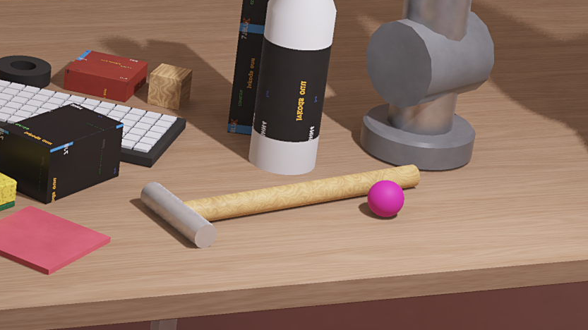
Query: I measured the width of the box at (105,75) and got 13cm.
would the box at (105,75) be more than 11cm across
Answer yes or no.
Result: Yes
